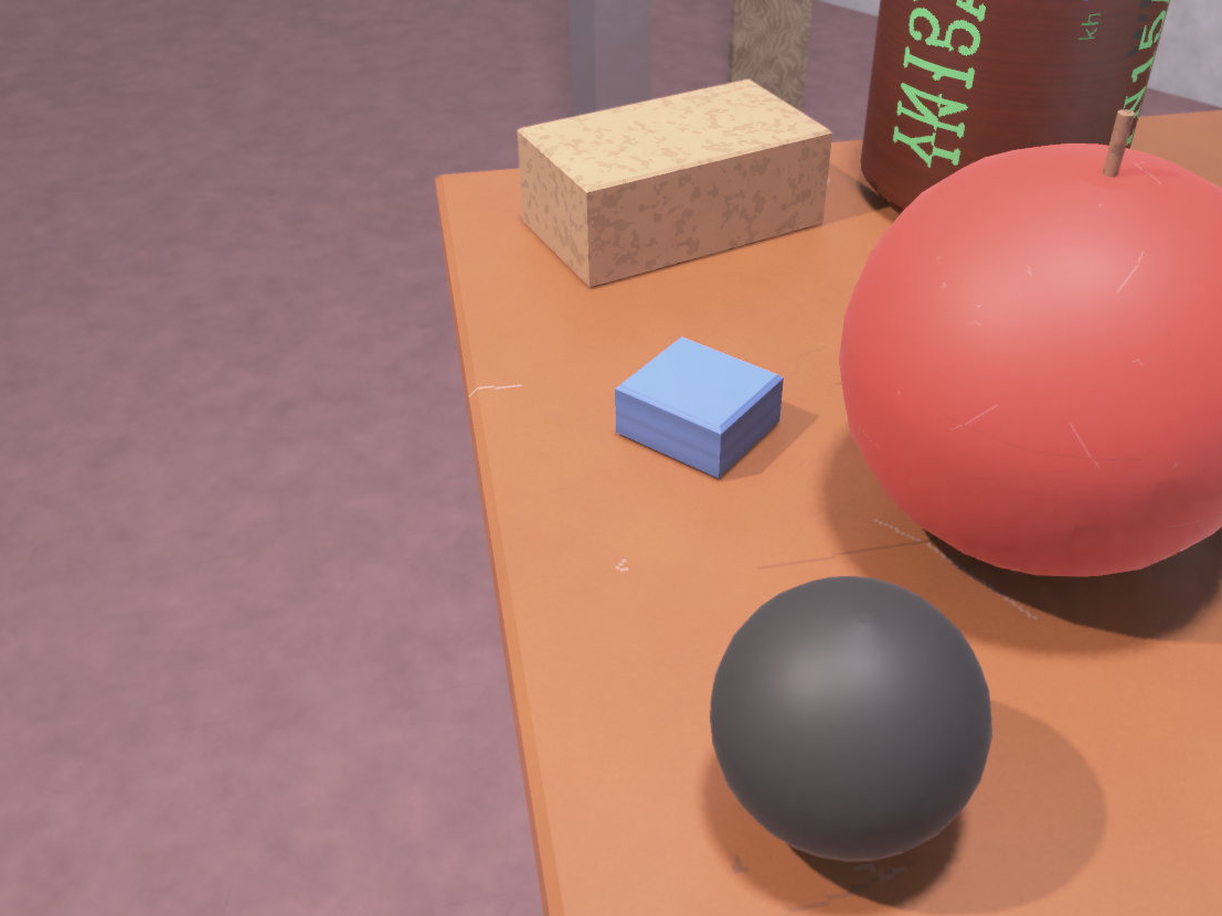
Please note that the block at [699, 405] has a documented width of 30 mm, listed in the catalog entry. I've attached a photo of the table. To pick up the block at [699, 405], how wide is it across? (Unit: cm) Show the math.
True span ≈ 3.0 cm (from the question)
Answer: 3.0 cm
